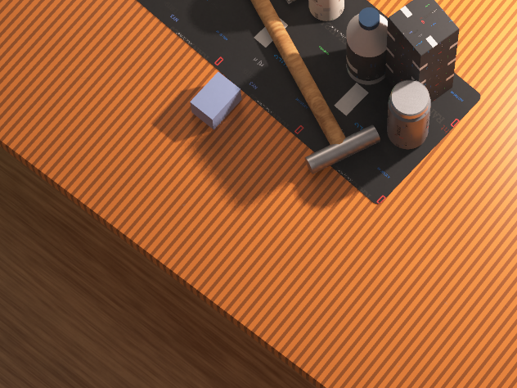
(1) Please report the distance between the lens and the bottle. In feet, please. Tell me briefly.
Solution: It's roughly 10.4 ft from the lens.
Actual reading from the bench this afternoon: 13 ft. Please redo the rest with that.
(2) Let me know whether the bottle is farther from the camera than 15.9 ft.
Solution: No.
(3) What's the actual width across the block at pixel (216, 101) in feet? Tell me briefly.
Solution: 0.3 ft
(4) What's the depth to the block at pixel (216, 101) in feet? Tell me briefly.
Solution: The camera is 13.3 ft from the block at pixel (216, 101).
